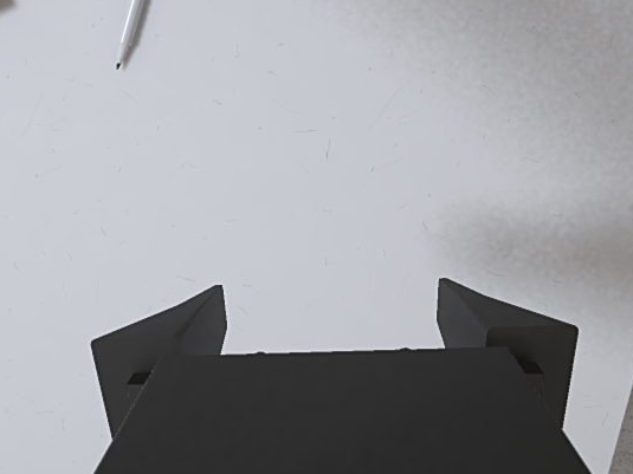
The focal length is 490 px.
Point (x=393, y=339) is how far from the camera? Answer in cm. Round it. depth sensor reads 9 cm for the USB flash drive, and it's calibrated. About 41 cm
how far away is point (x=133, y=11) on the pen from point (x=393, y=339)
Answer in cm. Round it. About 31 cm
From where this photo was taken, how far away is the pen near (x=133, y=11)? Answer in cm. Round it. About 32 cm
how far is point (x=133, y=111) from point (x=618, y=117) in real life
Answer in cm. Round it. About 34 cm
